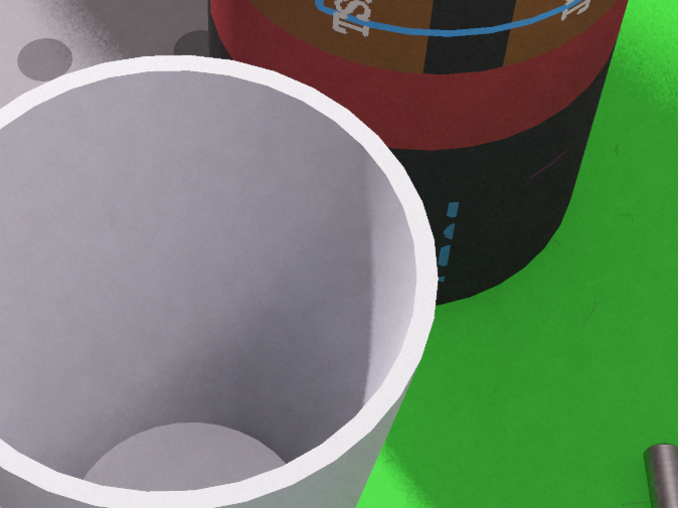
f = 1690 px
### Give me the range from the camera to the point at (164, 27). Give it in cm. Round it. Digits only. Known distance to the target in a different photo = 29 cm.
40

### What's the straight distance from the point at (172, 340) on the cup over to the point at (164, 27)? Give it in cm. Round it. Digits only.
11

